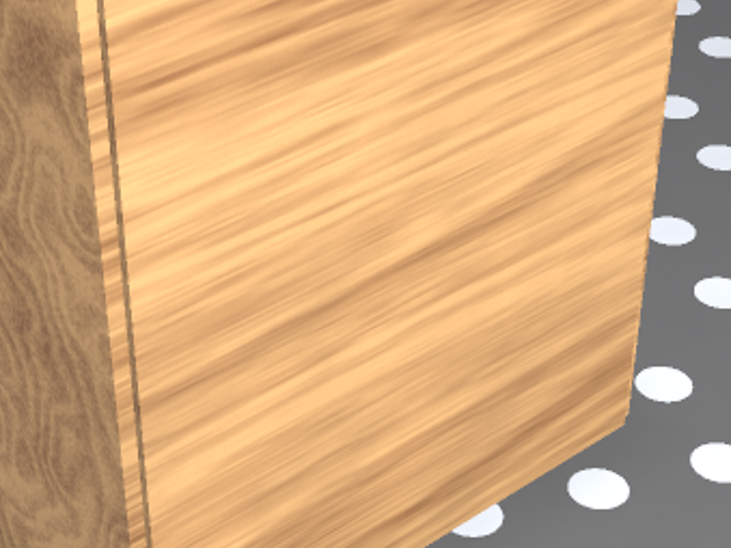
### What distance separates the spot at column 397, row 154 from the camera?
60 cm

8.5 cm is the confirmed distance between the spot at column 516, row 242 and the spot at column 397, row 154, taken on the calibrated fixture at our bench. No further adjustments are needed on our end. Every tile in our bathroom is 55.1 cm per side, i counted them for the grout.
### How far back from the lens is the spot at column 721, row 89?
101.5 cm

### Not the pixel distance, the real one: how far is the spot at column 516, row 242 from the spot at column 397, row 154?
8.5 cm

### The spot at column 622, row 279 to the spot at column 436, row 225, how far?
12.4 cm

